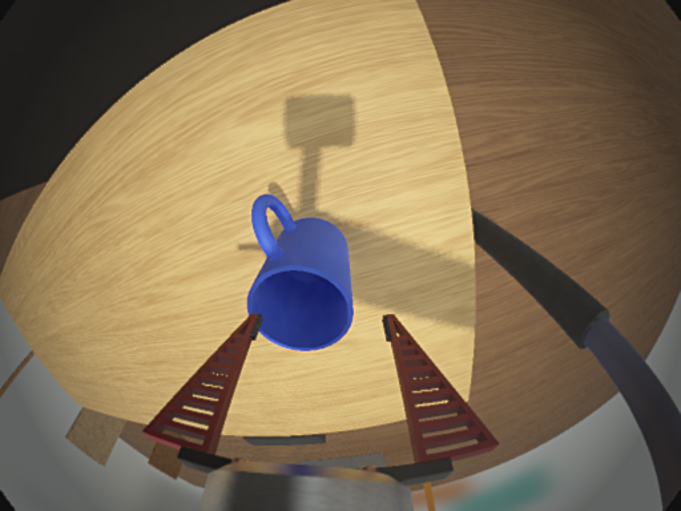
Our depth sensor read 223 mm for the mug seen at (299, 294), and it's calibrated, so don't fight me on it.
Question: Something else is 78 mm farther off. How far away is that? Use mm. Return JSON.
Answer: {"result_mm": 301}

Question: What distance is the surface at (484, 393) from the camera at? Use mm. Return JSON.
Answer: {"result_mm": 1370}

